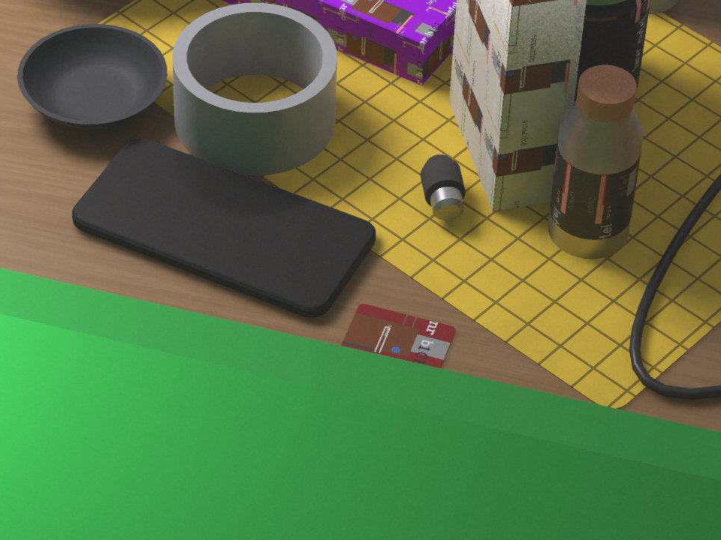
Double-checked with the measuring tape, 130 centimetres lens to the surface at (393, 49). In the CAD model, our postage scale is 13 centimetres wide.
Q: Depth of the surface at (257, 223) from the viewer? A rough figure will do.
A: 122 centimetres
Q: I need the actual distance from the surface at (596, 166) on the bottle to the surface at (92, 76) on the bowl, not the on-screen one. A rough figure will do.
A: 28 centimetres
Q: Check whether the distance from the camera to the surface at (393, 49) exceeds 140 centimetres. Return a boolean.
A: false
